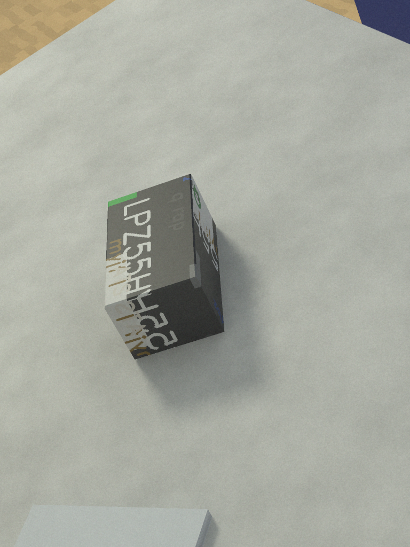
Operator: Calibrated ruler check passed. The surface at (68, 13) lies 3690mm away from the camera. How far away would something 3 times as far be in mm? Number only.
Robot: 11070
